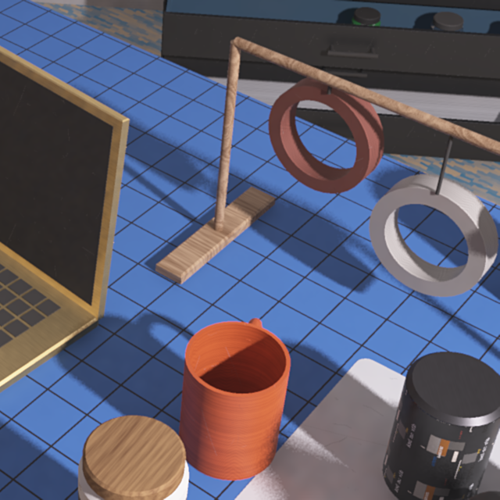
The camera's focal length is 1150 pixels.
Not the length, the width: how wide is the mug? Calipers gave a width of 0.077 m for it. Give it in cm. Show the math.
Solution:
Physical size = 7.7 cm, as given
There's nothing to calculate: the width is 7.7 cm.
